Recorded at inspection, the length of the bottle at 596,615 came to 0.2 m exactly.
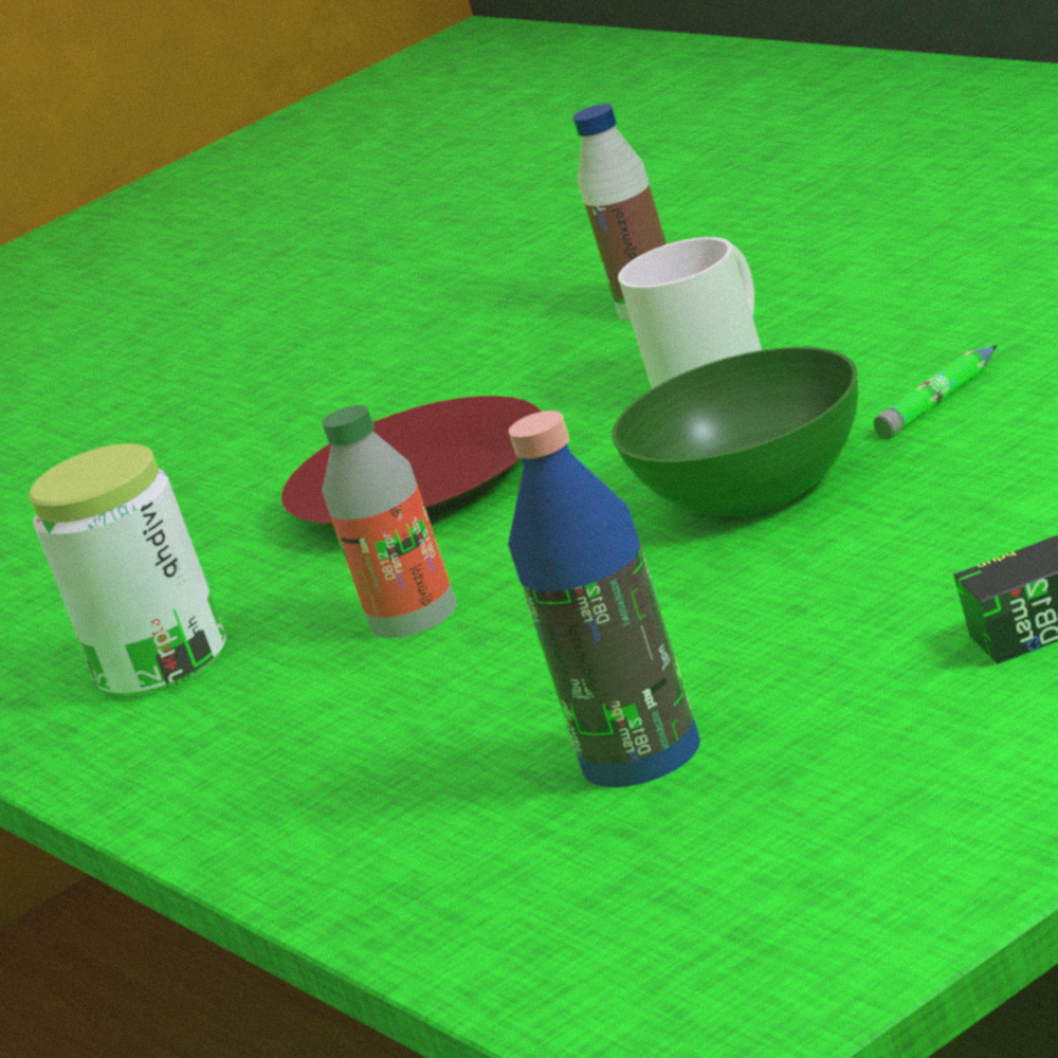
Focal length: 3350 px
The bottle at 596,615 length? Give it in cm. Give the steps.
Real span: about 20.0 cm (as stated)
There's nothing to calculate: the length is 20.0 cm.
